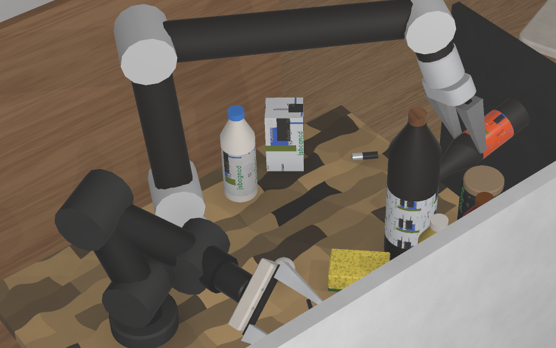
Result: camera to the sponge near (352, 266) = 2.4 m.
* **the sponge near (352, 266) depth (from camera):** 2.4 m
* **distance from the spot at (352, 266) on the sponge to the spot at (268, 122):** 0.4 m
